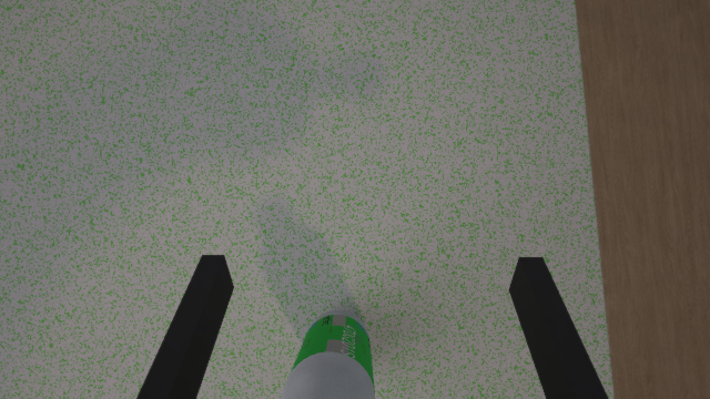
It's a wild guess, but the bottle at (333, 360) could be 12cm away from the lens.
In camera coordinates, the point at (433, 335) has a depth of 34.7cm.
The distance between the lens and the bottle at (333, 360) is 23.3cm.
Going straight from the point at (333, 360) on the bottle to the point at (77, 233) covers 26.4cm.
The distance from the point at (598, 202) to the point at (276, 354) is 108.2cm.
